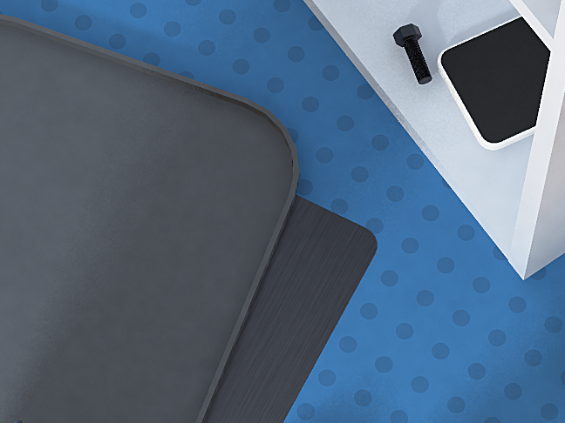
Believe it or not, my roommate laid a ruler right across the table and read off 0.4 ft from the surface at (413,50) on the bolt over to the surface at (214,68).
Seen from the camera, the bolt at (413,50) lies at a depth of 7 ft.
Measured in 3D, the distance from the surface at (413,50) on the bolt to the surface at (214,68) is 0.4 ft.
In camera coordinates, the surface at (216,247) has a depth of 6.9 ft.
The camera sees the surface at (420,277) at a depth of 6.9 ft.
